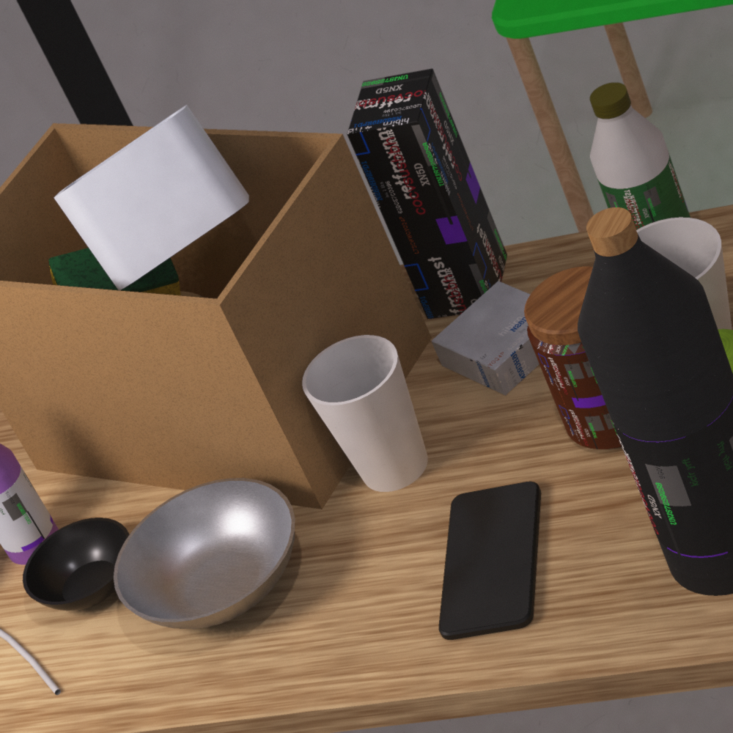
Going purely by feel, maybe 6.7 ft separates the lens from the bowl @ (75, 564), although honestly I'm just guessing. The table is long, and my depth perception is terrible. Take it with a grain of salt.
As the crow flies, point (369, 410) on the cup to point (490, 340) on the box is 0.5 ft.
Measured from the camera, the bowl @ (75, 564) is 6.6 ft away.
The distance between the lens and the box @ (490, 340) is 6.6 ft.
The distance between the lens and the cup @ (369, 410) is 6.2 ft.
